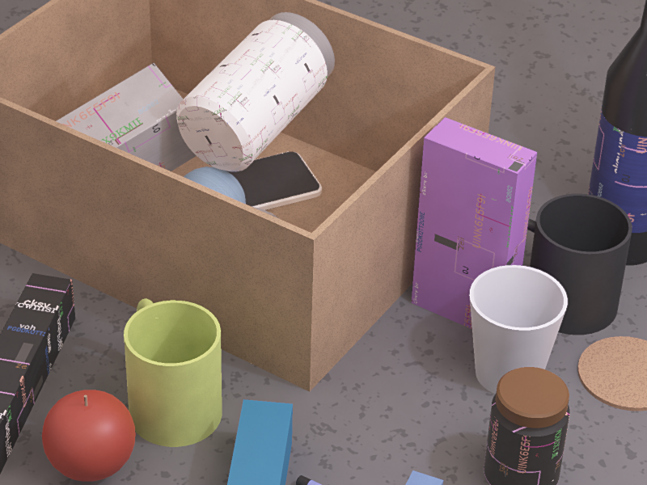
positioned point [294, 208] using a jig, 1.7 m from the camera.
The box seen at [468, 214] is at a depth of 1.5 m.
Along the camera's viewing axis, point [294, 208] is 1.7 m out.
